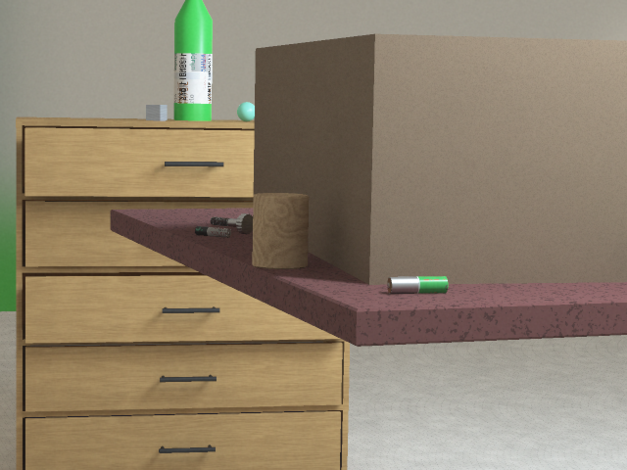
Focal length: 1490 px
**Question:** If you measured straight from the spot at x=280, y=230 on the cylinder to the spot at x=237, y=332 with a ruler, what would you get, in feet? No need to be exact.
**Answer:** 6 feet

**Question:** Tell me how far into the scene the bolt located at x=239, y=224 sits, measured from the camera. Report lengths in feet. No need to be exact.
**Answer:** 6 feet

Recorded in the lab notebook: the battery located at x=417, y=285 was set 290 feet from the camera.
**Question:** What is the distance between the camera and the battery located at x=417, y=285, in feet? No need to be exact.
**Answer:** 290 feet can't be right. It looks like about 4 feet.

